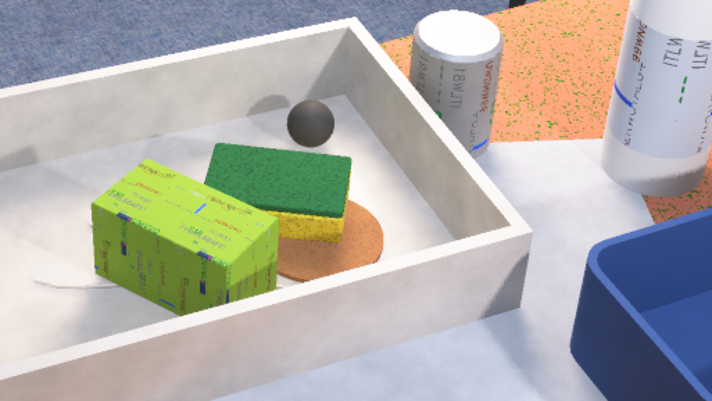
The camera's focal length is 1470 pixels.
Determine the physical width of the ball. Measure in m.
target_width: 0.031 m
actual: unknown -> 0.038 m
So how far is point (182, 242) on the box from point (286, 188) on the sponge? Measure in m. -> 0.134 m
